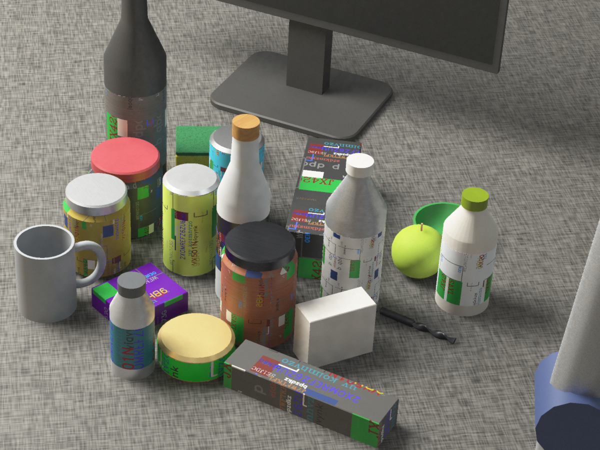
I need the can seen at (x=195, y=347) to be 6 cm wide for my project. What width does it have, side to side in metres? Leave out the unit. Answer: 0.08
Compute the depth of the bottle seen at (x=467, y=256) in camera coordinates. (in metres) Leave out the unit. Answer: 1.82
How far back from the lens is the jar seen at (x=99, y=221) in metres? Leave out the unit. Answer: 1.85
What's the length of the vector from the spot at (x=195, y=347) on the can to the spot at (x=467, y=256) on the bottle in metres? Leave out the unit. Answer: 0.32
